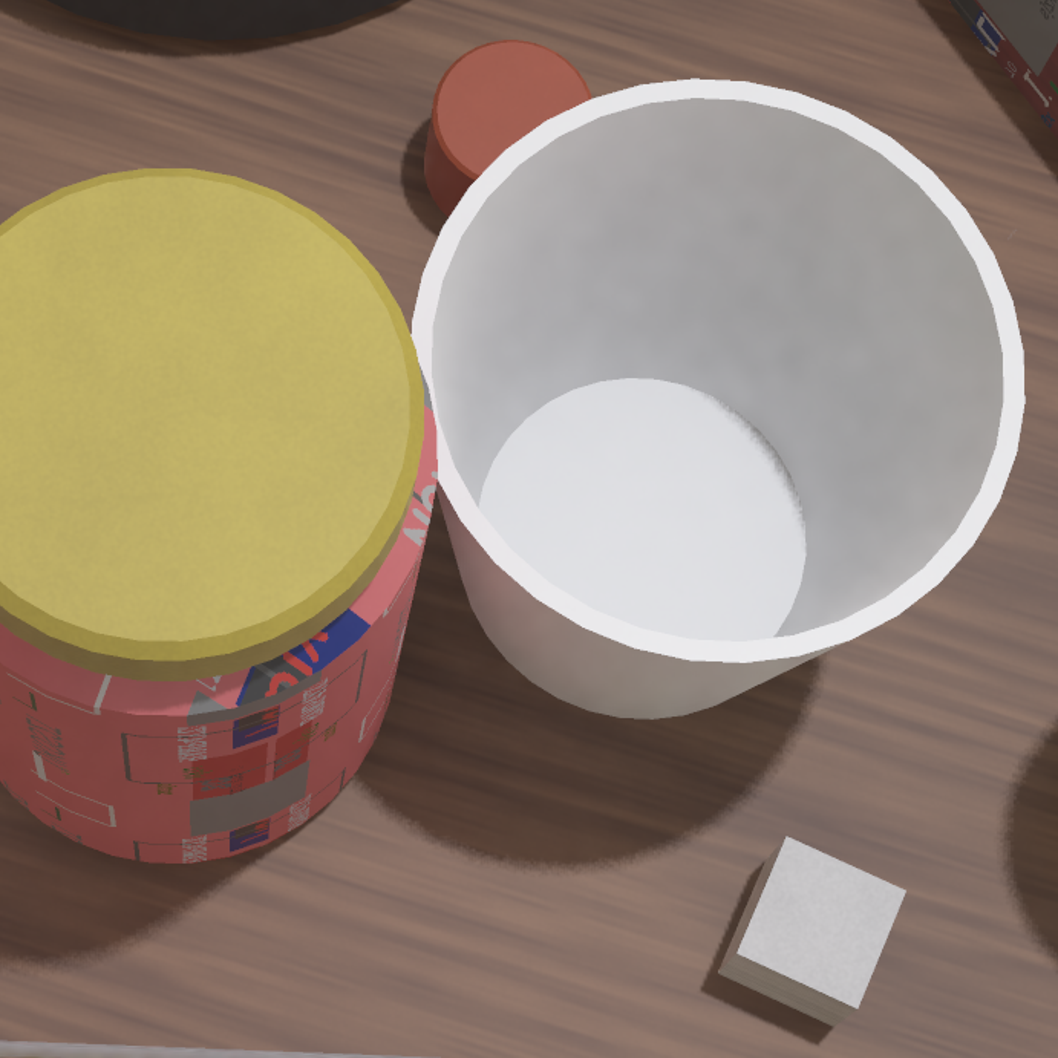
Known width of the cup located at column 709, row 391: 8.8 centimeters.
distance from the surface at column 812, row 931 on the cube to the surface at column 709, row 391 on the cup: 9.6 centimeters
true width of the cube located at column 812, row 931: 2.2 centimeters
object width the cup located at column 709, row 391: 8.8 centimeters
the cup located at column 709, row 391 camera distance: 55.9 centimeters
